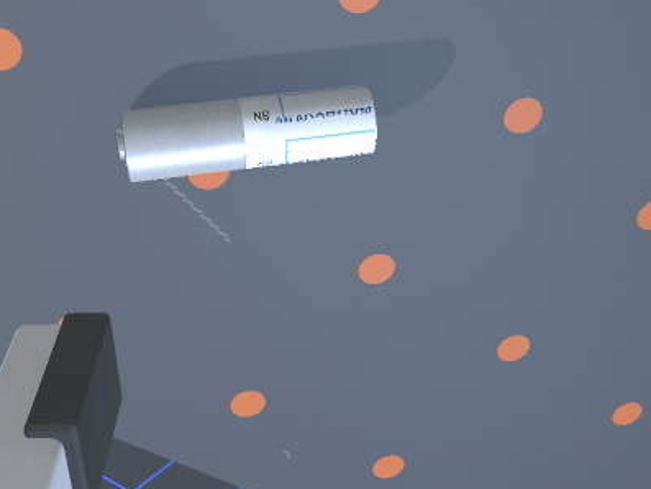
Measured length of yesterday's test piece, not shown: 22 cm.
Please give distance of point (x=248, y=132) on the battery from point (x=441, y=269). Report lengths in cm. 7.2 cm
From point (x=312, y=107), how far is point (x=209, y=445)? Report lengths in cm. 10.7 cm
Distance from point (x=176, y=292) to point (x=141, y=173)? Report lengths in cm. 4.5 cm
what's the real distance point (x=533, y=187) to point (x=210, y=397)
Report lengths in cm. 9.5 cm
